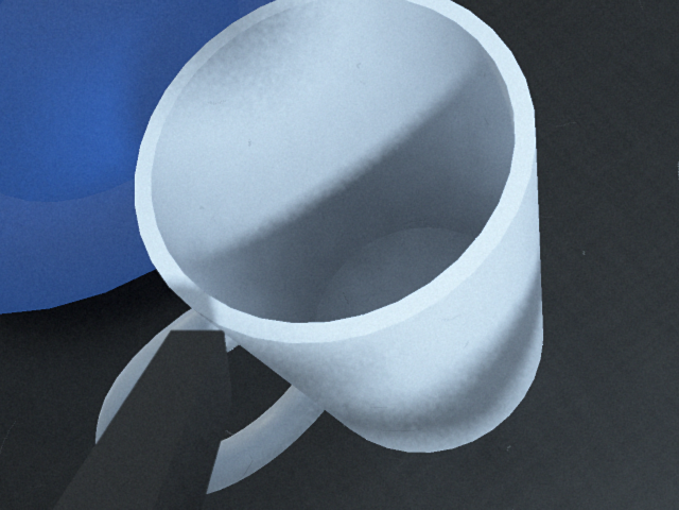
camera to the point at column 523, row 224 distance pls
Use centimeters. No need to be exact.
around 11 cm
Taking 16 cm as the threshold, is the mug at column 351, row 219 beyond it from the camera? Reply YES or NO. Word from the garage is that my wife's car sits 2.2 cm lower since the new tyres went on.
YES
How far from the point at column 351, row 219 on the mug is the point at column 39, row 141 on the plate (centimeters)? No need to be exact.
around 13 cm
